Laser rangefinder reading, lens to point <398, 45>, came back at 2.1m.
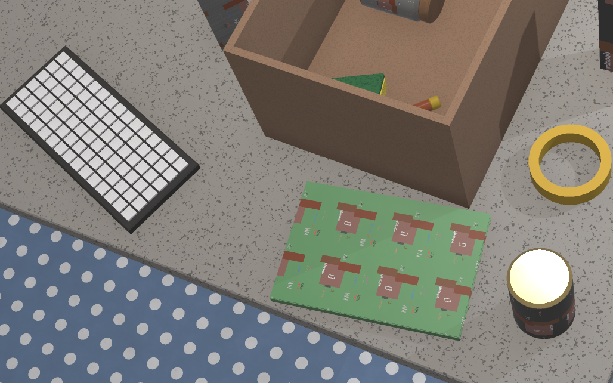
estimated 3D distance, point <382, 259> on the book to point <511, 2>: 0.41m.
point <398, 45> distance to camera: 2.1m.
